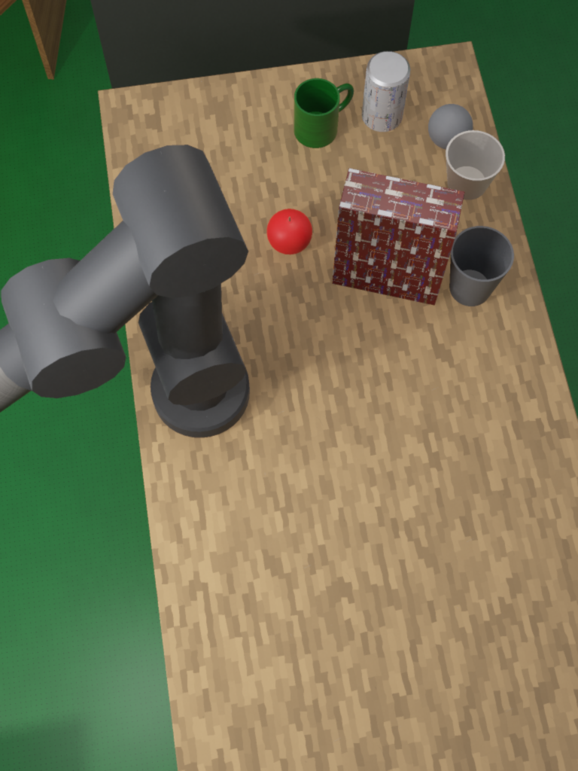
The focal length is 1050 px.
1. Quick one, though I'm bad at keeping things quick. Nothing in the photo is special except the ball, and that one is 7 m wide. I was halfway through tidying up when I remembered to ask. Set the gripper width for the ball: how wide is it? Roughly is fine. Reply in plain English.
Roughly 7 cm. The 7 m figure must have the wrong number or unit.
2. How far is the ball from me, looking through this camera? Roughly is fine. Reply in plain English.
The depth is 162 cm.
